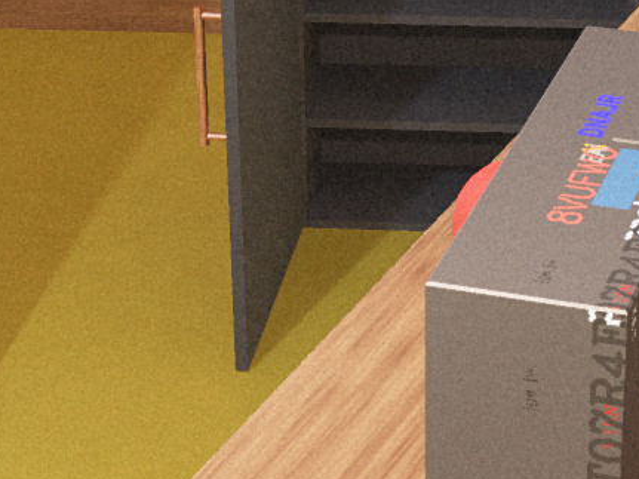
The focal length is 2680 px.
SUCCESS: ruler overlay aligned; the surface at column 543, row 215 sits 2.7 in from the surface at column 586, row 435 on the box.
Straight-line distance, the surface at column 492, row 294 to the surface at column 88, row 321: 92.5 in.
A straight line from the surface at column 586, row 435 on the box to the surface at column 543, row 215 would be 2.7 in long.
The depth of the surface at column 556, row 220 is 30.6 in.
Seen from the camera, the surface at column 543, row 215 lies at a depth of 30.7 in.
